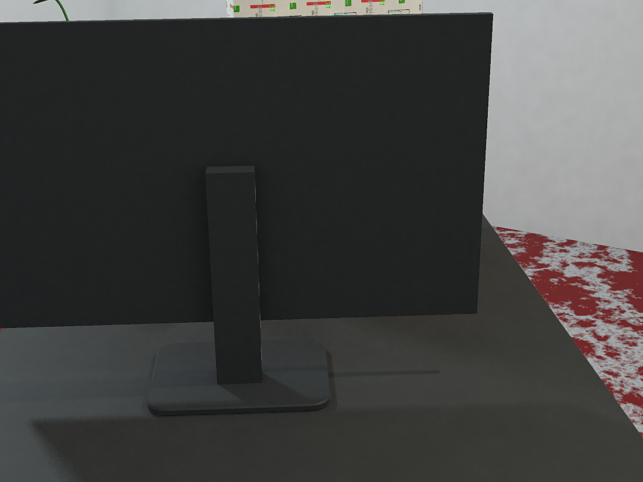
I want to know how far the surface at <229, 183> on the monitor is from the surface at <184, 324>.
~336 mm.
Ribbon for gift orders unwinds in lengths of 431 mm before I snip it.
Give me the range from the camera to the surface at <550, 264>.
~3888 mm.
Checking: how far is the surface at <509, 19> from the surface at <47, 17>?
~2182 mm.
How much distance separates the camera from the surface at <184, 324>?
~1360 mm.
